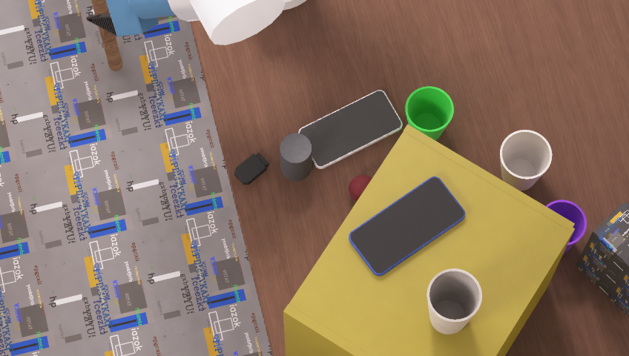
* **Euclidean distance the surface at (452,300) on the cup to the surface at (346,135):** 1.5 ft
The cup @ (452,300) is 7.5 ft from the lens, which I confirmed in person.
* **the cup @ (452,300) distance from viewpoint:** 7.5 ft
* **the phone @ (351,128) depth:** 8.7 ft
